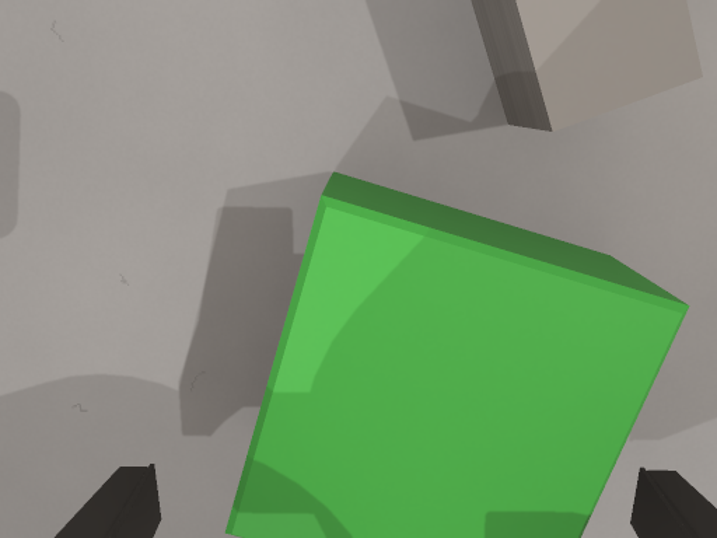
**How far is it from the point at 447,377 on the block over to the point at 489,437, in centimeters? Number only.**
1.1

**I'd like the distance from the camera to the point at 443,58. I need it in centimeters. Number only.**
10.4

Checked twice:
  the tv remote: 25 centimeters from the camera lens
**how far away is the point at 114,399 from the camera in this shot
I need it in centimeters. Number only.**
12.2

